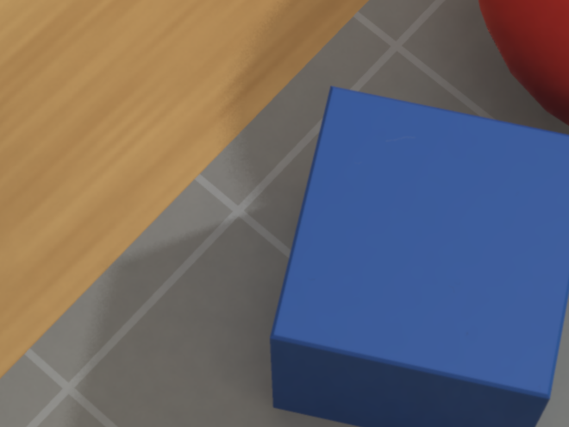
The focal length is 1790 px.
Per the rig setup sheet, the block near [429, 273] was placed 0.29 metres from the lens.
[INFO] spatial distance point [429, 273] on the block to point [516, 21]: 0.049 metres
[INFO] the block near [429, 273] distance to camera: 0.29 metres
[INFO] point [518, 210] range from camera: 0.294 metres
